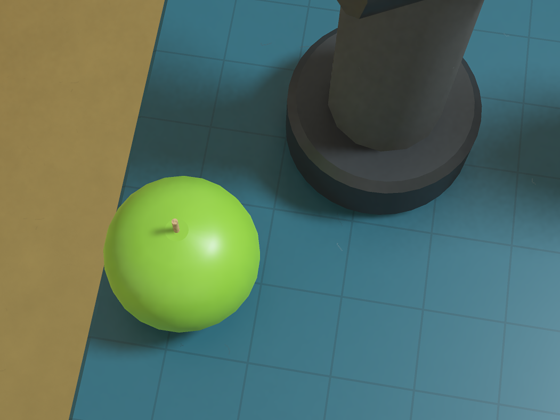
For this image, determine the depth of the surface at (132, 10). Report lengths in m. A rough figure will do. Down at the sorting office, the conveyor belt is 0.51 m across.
About 1.37 m.

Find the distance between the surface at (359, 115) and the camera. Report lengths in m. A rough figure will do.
About 0.43 m.

